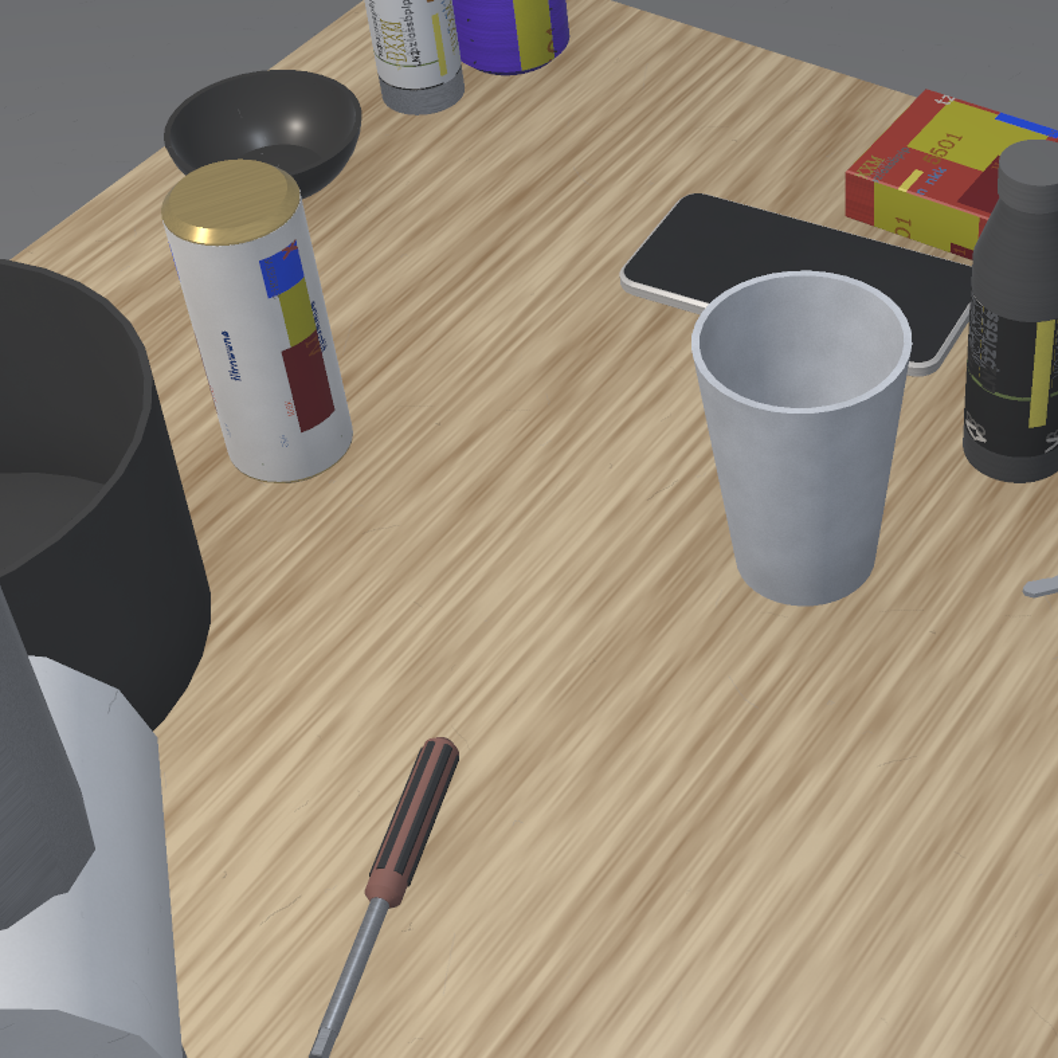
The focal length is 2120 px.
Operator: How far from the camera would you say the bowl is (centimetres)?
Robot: 106.7 cm
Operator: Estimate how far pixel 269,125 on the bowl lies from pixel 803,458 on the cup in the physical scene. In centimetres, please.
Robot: 43.5 cm
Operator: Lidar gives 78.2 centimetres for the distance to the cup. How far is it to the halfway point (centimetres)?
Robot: 39.1 cm
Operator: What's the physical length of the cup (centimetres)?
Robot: 13 cm
